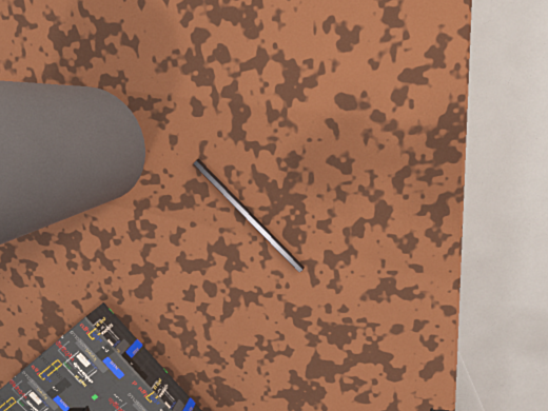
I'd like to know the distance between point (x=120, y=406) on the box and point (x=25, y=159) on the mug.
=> About 18 cm.
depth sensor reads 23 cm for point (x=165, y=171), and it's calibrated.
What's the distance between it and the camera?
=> 23 cm.
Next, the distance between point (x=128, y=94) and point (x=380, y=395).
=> About 22 cm.
